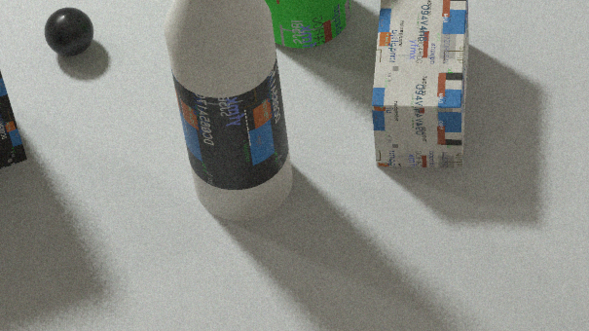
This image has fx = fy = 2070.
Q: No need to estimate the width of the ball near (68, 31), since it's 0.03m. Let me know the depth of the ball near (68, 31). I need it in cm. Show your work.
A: Actual span ≈ 3.0 cm (your figure)
Opposite edges: (51, 14), (86, 48)
Span in the image = √((86 - 51)² + (48 - 14)²) = 49 px
Depth = focal length × actual span / span in the image = 2070 × 3.0 / 49 = 126.7 cm
